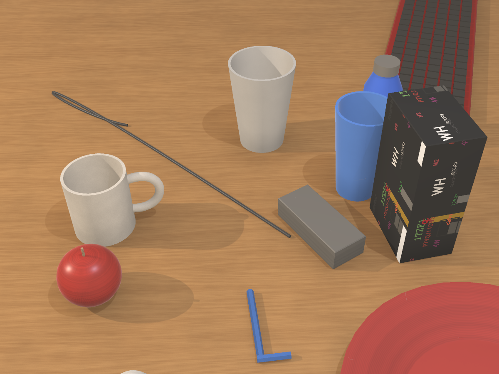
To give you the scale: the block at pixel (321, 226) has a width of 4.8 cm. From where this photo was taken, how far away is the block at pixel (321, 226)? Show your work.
True size = 4.8 cm (as stated)
Opposite edges: (305, 241), (336, 209)
Size in the image = sqrt((336 - 305)**2 + (241 - 209)**2) = 45 px
Focal length ~ 620 px
Distance = focal length * true size / size in the image = 620 * 4.8 / 45 = 66.1 cm
